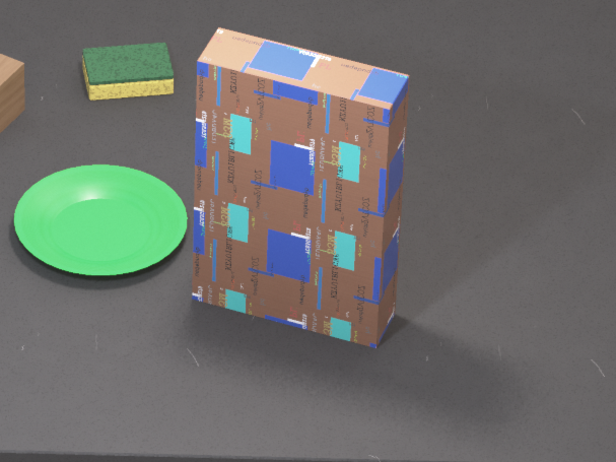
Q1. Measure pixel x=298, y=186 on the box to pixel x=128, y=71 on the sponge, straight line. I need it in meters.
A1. 0.4

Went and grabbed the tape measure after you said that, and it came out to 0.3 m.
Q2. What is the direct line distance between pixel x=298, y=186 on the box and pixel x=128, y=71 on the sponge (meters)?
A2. 0.3

